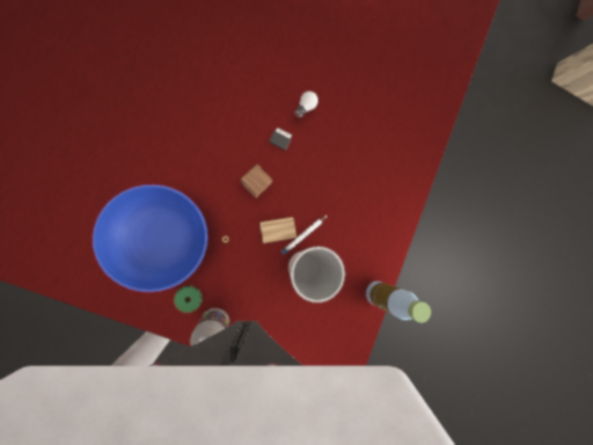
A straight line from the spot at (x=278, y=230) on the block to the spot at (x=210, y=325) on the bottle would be 19.3 centimeters long.
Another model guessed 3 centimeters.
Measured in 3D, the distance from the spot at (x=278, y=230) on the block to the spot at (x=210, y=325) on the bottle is 19.3 centimeters.
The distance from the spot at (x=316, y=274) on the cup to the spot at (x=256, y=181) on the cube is 20.6 centimeters.
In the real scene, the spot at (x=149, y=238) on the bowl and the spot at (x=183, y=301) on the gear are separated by 12.5 centimeters, point to point.
